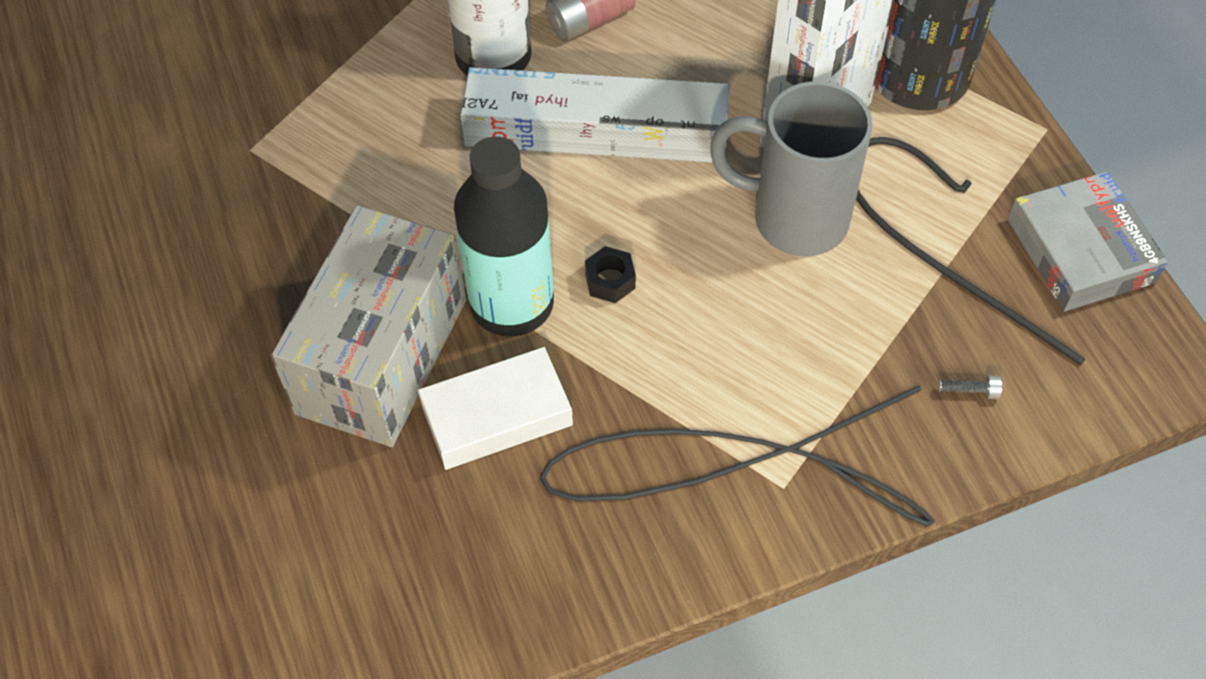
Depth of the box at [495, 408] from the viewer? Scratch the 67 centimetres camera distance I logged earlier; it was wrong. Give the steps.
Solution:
True size ≈ 5.4 cm
Opposite edges: (482, 368), (510, 447)
Size in pixels = √((510 - 482)² + (447 - 368)²) = 84 px
Focal length ≈ 1430 px
Distance from the camera = focal length × true size / size in pixels = 1430 × 5.4 / 84 = 91.9 cm
